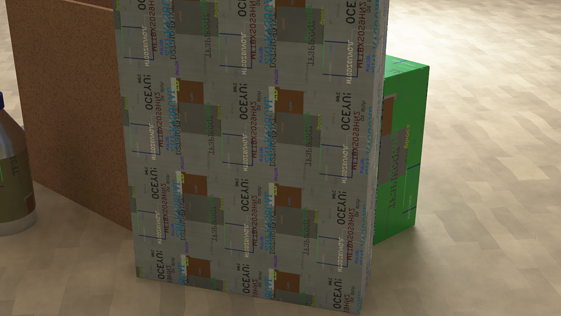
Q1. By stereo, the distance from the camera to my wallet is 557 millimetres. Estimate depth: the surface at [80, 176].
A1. 728 millimetres.

